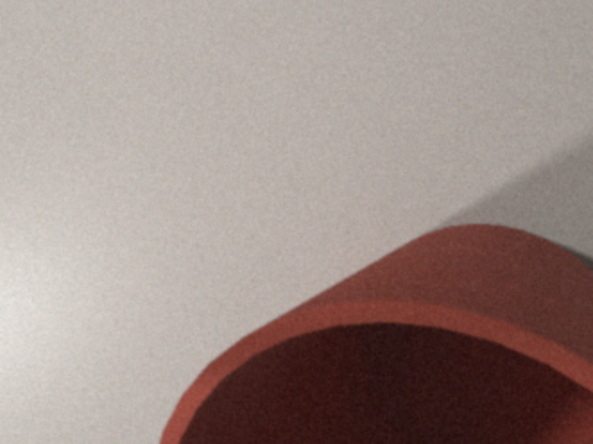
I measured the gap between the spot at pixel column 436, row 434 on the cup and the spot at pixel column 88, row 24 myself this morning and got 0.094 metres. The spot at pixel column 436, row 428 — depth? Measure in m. 0.152 m
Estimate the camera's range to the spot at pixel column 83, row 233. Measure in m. 0.168 m
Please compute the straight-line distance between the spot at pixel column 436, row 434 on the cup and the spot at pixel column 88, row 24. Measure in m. 0.094 m
